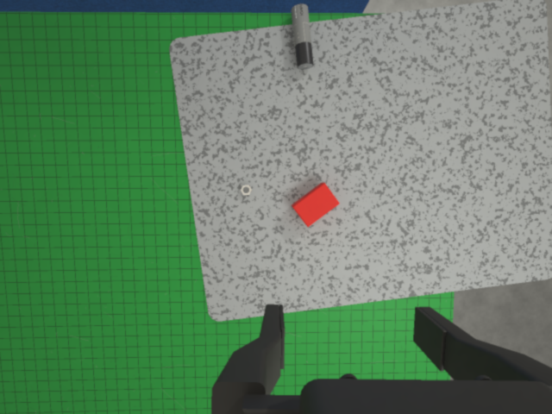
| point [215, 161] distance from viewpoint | 0.387 meters |
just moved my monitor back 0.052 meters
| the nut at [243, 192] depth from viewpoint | 0.385 meters |
